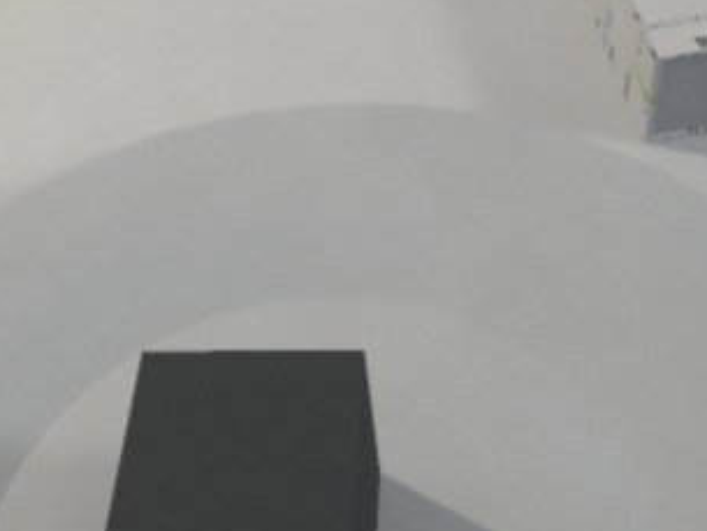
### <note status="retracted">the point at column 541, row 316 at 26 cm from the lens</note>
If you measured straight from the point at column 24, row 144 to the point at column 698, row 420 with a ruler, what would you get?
That's roughly 21.7 cm.

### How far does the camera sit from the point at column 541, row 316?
It's 30.9 cm away.

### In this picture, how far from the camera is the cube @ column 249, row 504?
The camera is 23 cm from the cube @ column 249, row 504.

